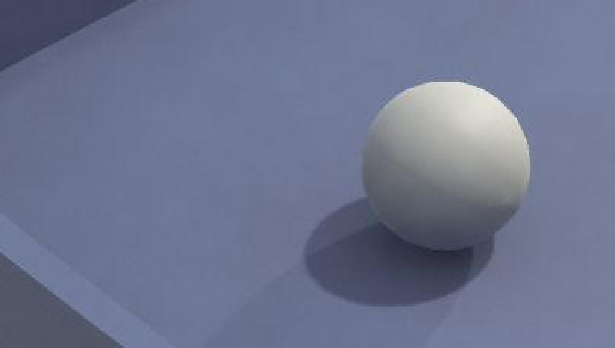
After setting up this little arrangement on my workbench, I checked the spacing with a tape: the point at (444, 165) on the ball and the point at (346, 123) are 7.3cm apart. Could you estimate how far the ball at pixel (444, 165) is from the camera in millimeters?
Approx. 807 millimeters

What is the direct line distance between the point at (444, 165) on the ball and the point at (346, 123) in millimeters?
73 millimeters

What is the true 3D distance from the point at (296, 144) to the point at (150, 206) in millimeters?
Approx. 45 millimeters

